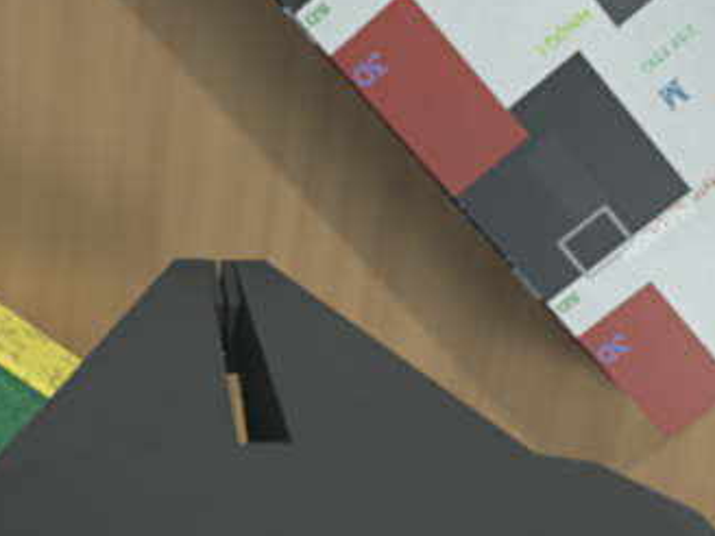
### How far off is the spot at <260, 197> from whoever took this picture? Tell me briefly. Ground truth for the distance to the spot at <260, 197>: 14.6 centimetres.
The depth of the spot at <260, 197> is 14.6 centimetres.

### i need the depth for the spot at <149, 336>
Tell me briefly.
The camera is separated from the spot at <149, 336> by 9.9 centimetres.

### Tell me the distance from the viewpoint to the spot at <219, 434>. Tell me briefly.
The spot at <219, 434> is at a depth of 7.6 centimetres.

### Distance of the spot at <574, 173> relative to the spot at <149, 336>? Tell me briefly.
Taking depth into account, the spot at <149, 336> and the spot at <574, 173> are 7.2 centimetres apart.

